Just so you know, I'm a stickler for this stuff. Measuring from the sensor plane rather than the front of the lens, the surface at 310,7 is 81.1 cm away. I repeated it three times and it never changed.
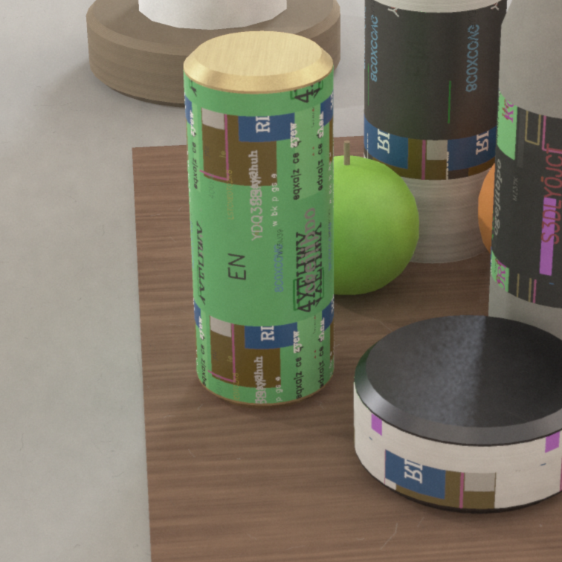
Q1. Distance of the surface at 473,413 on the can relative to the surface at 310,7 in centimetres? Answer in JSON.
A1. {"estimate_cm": 35.8}

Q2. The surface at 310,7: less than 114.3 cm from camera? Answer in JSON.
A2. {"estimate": true}

